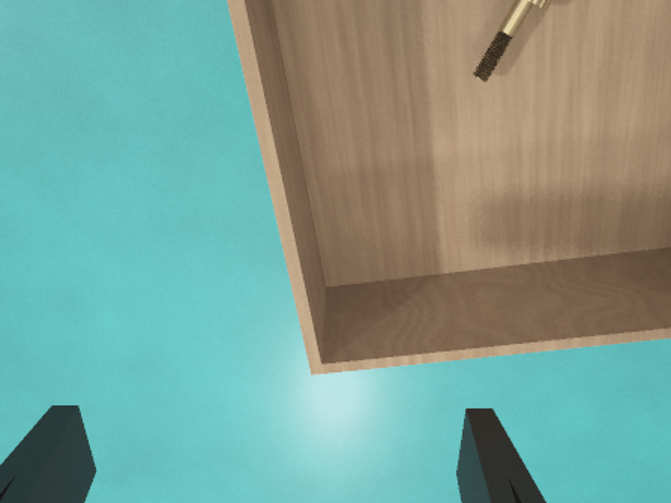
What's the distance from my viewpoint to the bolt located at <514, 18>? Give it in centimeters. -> Approximately 14 cm.
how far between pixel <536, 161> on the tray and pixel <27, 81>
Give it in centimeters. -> About 13 cm.
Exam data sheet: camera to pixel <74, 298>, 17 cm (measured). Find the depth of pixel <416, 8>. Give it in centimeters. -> The camera is 13 cm from pixel <416, 8>.
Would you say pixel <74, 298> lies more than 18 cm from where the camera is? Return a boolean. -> false
